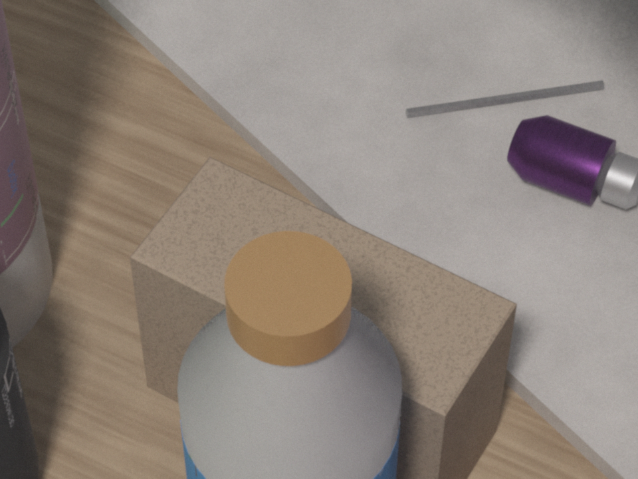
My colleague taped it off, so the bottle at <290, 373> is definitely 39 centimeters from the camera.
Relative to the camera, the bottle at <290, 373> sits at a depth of 39 centimeters.
